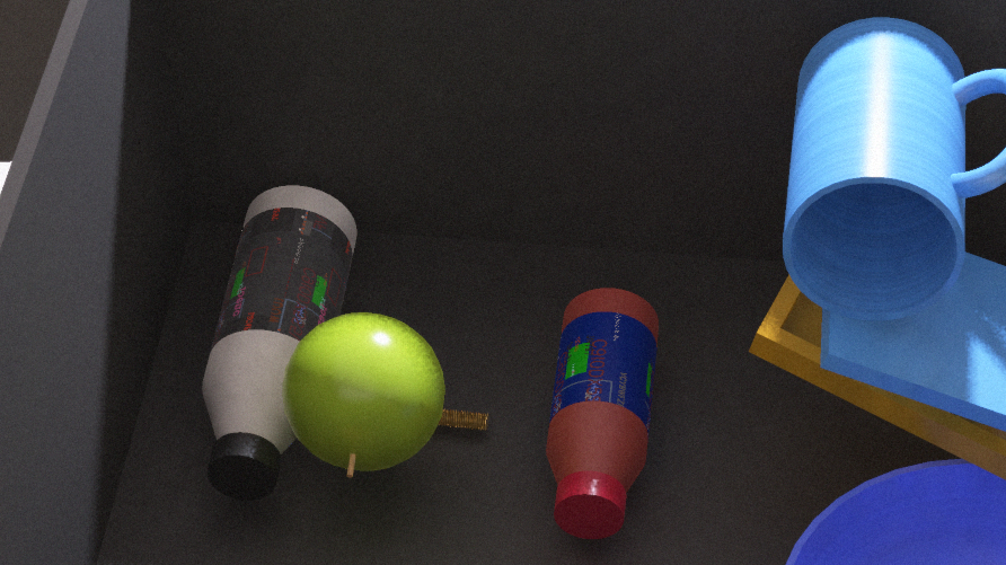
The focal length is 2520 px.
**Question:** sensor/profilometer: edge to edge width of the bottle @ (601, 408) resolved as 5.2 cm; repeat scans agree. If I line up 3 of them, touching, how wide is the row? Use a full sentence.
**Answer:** It works out to 15.6 cm.

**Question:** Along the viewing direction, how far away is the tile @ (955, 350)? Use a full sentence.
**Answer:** The scene depth at the tile @ (955, 350) is 126.8 cm.

